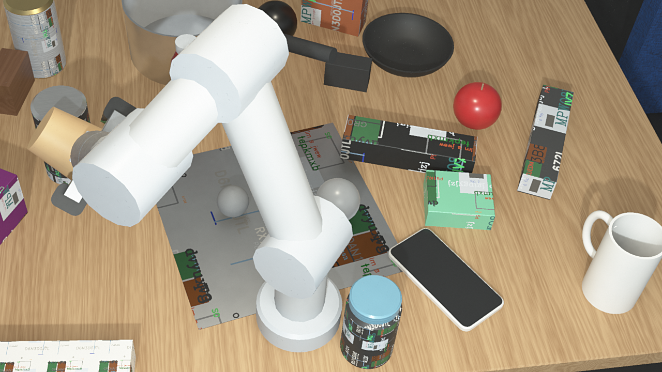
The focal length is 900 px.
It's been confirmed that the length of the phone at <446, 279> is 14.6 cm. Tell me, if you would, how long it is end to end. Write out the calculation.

True size ≈ 14.6 cm (from the question)
There's nothing to calculate: the length is 14.6 cm.
